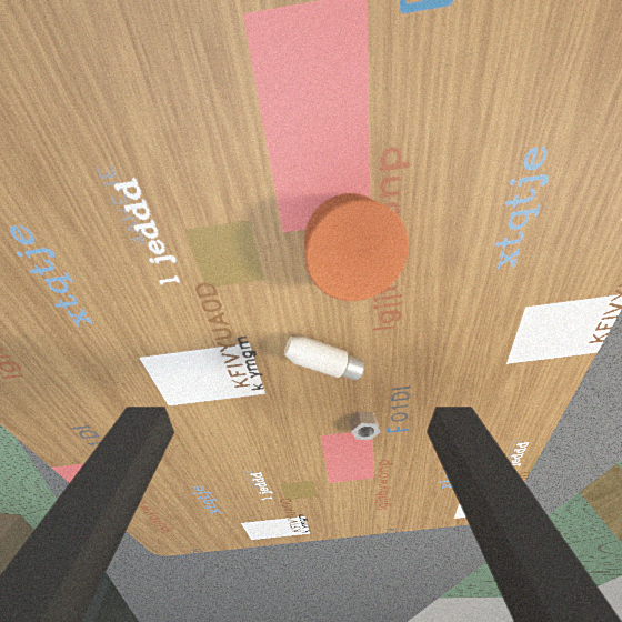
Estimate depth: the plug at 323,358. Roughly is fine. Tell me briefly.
That's 15 cm.
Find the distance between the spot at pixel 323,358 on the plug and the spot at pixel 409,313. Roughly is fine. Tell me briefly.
That's roughly 6 cm.
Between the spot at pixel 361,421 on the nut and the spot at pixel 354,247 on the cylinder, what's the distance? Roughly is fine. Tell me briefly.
14 cm
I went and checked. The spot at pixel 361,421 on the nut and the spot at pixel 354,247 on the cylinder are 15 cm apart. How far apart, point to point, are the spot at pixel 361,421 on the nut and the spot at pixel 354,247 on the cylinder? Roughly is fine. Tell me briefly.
No need to estimate: it's 15 cm.
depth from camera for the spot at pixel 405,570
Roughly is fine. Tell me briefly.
The depth is 42 cm.
